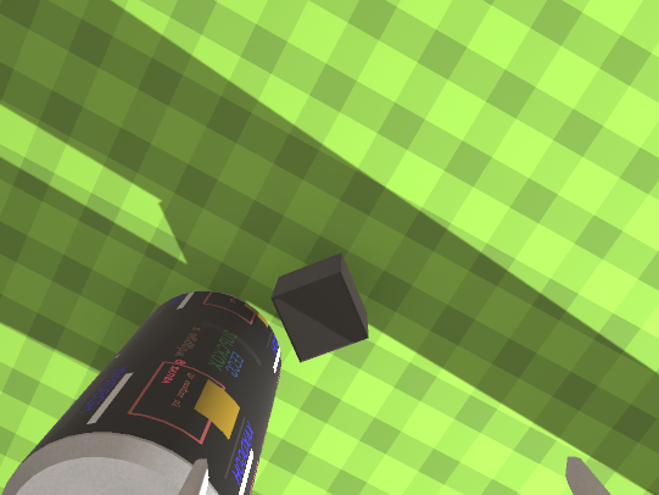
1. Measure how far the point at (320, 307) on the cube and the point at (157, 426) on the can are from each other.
Close to 9 cm.
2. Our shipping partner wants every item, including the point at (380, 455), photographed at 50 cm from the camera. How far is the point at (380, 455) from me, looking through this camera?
28.8 cm.
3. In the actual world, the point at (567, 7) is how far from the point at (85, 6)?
Estimated: 19.1 cm.
